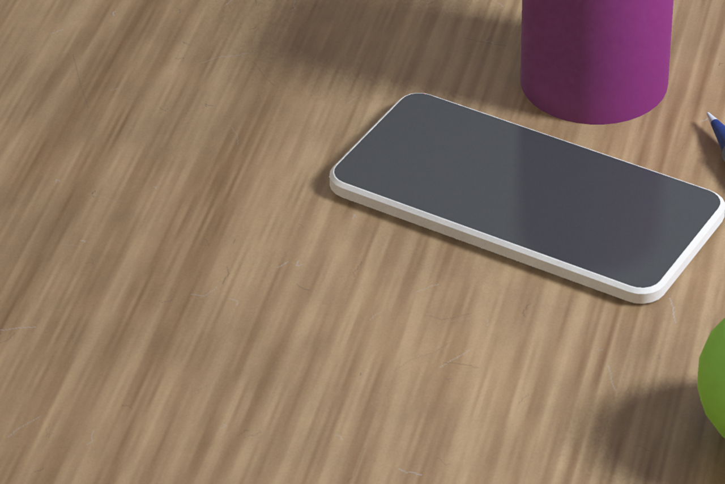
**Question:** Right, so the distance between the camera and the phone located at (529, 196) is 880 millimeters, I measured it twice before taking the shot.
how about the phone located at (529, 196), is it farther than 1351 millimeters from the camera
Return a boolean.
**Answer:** False

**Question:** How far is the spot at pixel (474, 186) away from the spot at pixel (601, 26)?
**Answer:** 64 millimeters.

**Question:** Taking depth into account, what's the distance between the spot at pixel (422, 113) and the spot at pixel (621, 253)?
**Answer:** 92 millimeters.

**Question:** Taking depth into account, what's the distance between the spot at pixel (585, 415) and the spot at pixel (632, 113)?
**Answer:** 141 millimeters.

